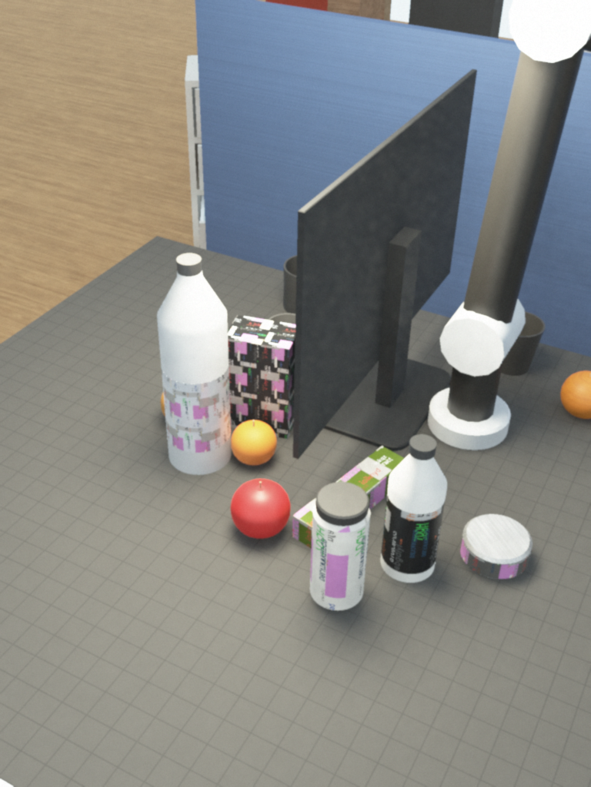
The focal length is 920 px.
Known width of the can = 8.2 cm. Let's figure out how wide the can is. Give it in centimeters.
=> 8.2
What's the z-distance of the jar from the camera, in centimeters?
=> 100.8
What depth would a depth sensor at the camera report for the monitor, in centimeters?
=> 123.6
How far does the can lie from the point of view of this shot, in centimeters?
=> 111.8
